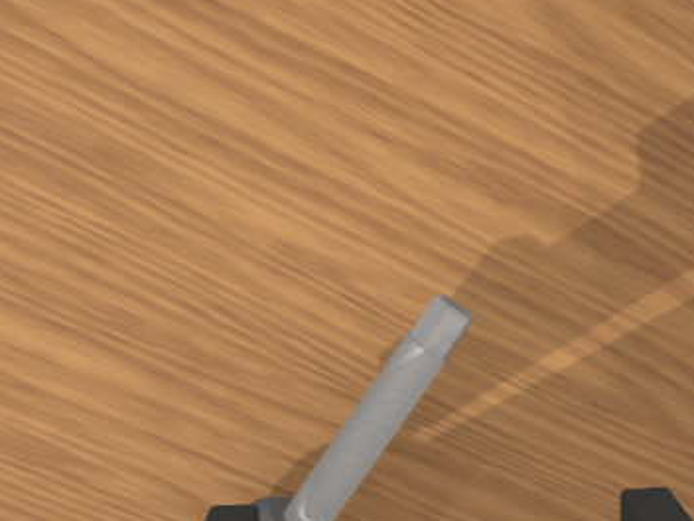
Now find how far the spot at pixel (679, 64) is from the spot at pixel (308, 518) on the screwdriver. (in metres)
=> approx 0.121 m
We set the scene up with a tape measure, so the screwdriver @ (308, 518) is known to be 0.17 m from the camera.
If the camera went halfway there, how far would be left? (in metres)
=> That comes to 0.085 m.
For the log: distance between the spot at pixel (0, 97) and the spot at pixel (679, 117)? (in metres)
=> I get 0.14 m.
